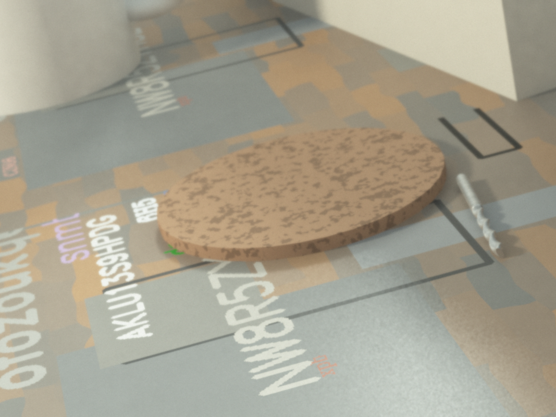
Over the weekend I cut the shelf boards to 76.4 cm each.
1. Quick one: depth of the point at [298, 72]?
It's roughly 59.4 cm from the lens.
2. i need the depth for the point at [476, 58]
It's about 53.6 cm away.
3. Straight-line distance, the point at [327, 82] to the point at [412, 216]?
My estimate is 13.5 cm.
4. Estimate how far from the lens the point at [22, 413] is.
39 cm.
